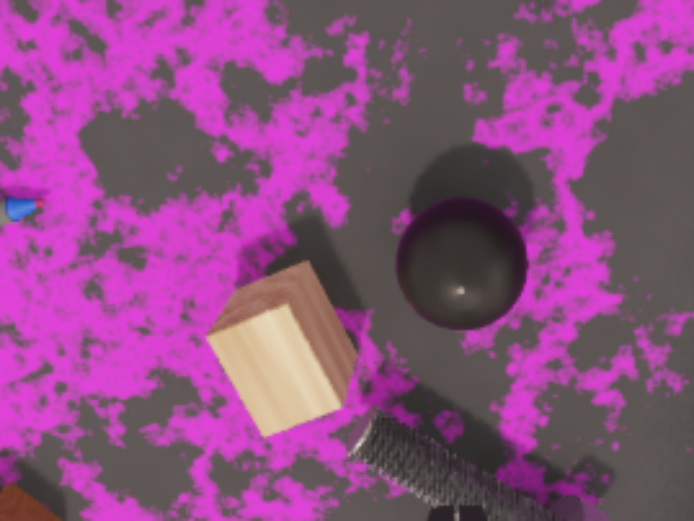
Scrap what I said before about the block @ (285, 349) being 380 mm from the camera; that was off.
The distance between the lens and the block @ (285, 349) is 276 mm.
